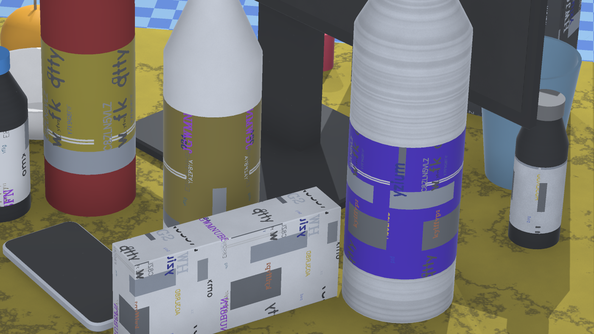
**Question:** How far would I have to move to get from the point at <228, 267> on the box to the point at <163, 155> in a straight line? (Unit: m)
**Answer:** That's roughly 0.12 meters.

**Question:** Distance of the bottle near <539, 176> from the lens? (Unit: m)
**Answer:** It's 1.84 meters away.

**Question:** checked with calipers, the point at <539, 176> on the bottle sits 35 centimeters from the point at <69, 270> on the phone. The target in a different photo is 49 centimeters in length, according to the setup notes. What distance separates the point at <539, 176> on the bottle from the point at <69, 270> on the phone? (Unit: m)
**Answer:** 0.35 meters

